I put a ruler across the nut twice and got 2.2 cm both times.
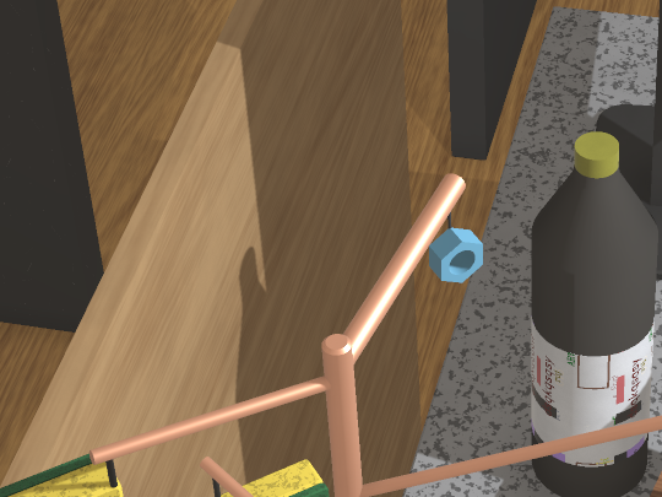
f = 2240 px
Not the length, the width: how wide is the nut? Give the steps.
Physical size = 2.2 cm (from the question)
Answer: 2.2 cm
